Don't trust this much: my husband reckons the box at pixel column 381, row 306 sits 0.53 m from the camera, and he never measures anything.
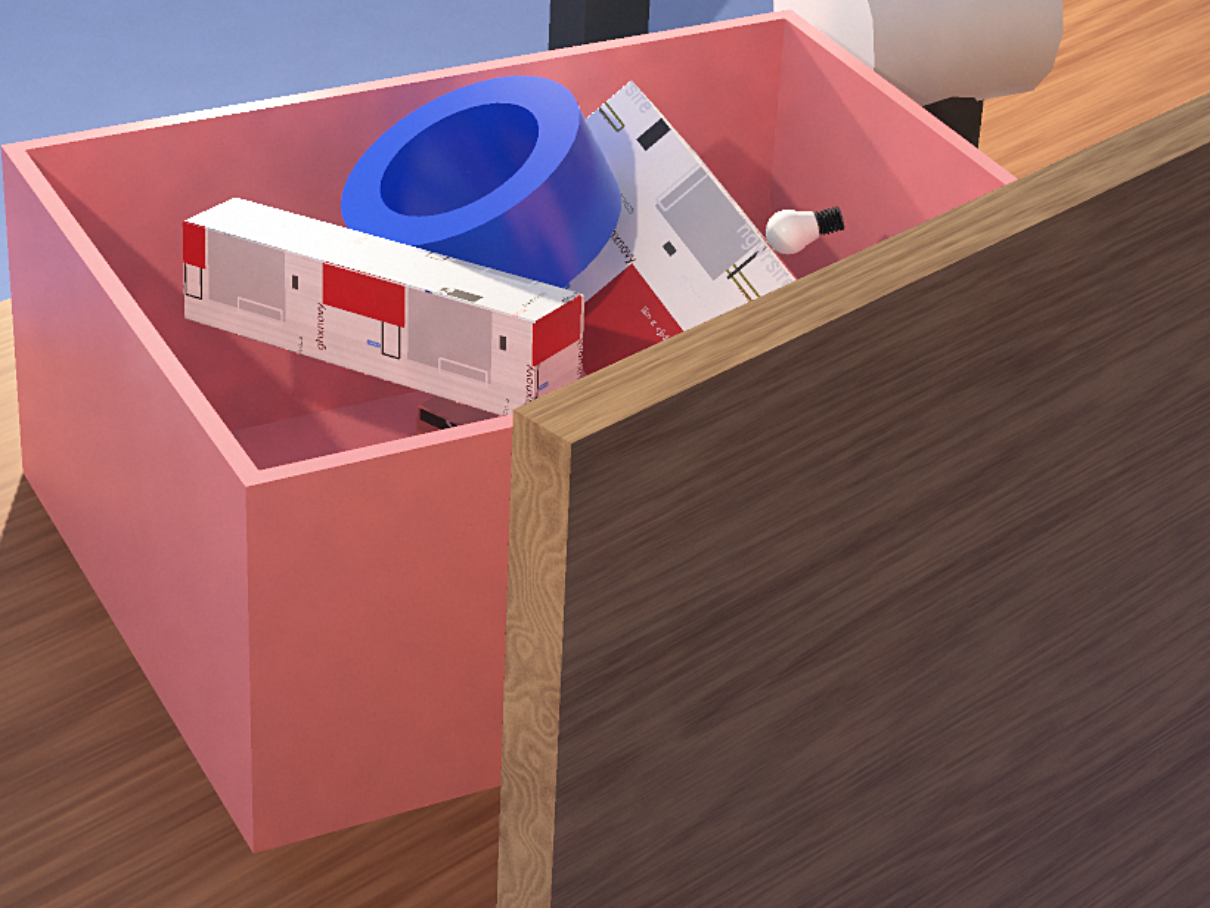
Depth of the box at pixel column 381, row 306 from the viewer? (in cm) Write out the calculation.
True size ≈ 5.7 cm
Edge pixels: (361, 372), (397, 242)
Apparent size = √((397 − 361)² + (372 − 242)²) = 135 px
Focal length ≈ 2950 px
Distance from the camera = focal length × true size ÷ apparent size = 2950 × 5.7 ÷ 135 = 124.6 cm
